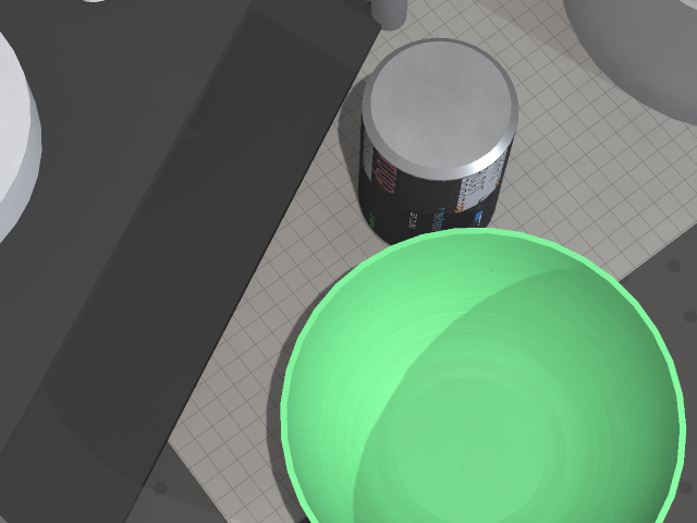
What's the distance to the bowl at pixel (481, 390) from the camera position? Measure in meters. Roughly 0.813 m
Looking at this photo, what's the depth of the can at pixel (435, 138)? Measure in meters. Roughly 0.744 m
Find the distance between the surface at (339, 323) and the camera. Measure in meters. Roughly 0.777 m
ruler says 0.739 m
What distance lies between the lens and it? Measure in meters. 0.739 m
